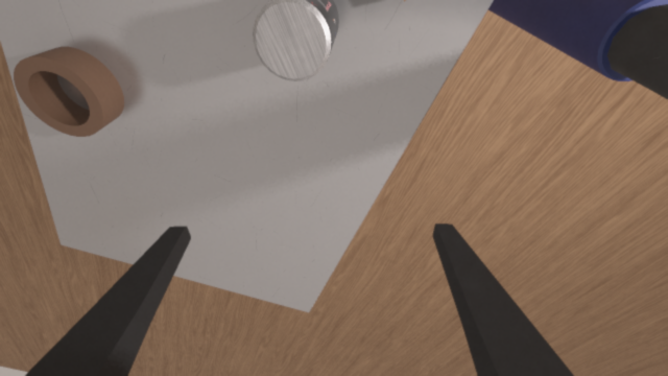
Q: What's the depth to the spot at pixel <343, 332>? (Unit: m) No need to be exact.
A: 2.32
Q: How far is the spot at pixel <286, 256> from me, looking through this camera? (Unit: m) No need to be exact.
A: 0.65
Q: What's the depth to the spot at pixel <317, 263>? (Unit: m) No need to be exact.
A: 0.66
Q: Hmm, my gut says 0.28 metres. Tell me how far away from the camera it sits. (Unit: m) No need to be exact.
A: 0.66
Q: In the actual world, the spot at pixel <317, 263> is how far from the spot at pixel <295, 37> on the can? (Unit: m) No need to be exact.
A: 0.47
